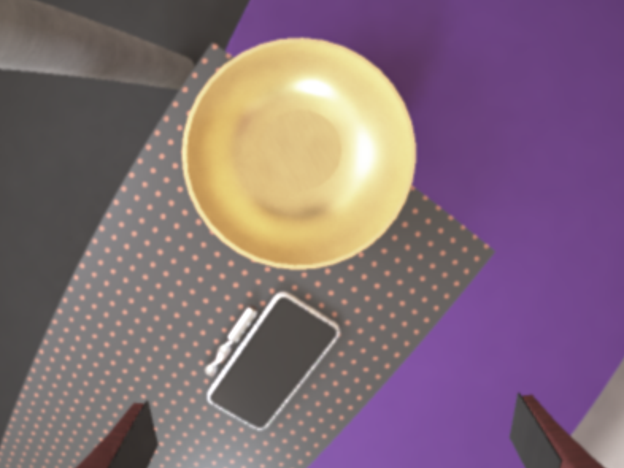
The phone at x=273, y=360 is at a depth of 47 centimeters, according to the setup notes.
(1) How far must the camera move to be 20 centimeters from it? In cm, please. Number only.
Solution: 27
